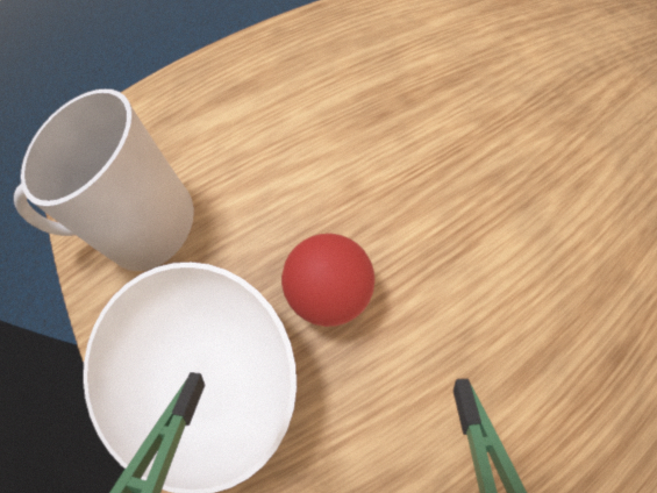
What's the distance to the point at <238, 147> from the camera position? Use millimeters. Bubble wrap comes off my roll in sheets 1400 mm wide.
approx. 308 mm

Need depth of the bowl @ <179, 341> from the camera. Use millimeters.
approx. 244 mm

